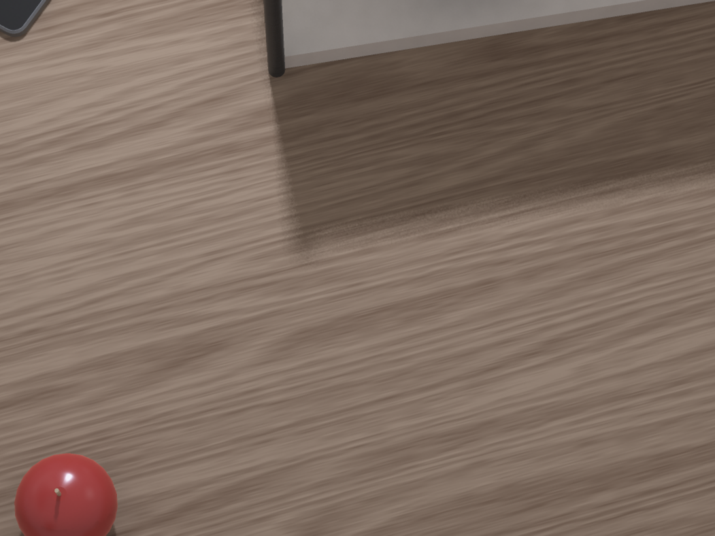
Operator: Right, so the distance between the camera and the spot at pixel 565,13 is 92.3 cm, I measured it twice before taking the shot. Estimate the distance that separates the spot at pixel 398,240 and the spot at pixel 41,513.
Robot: 23.9 cm
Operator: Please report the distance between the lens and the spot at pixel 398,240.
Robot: 88.8 cm
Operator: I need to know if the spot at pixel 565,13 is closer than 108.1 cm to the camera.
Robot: yes
